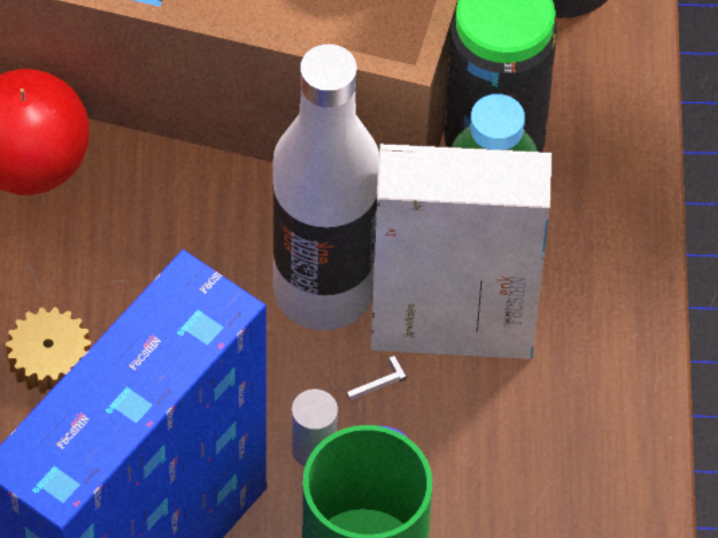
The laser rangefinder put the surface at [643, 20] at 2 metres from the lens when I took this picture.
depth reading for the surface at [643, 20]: 2 metres.
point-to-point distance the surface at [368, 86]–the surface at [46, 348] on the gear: 0.2 metres.
